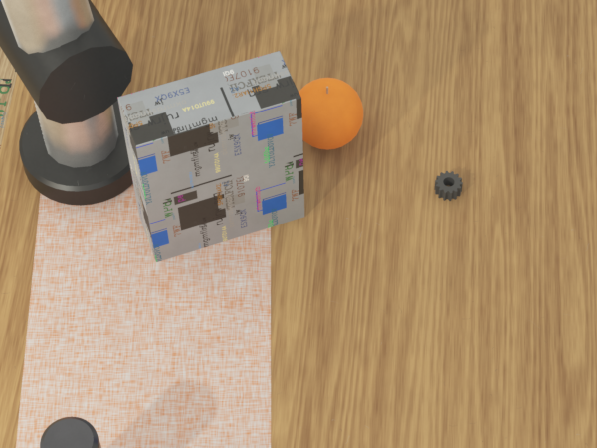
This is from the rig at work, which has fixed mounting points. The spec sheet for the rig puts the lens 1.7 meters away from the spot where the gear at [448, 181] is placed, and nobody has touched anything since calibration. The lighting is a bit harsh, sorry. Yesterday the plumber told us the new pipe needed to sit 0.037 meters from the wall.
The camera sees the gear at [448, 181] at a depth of 1.7 meters.
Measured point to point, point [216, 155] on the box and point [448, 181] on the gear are 0.3 meters apart.
